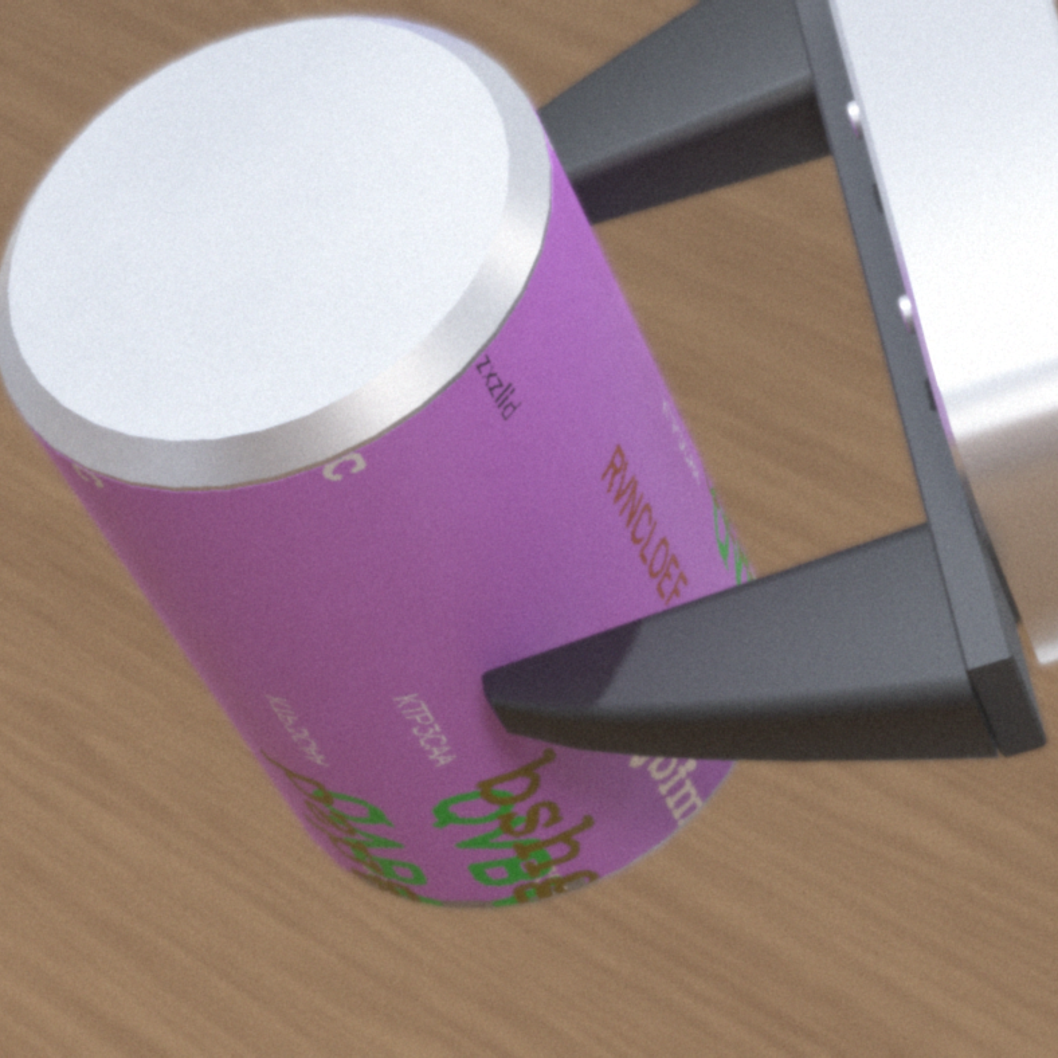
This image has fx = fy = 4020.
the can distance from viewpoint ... 47.4 cm
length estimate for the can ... 12.6 cm
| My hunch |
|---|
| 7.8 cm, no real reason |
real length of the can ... 12.6 cm
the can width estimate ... 7.2 cm
